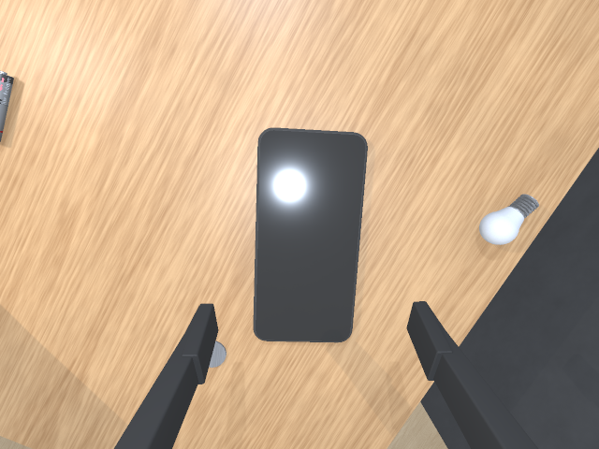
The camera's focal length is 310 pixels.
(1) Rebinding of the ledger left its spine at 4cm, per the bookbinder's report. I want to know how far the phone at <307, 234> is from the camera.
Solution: ~22.3cm
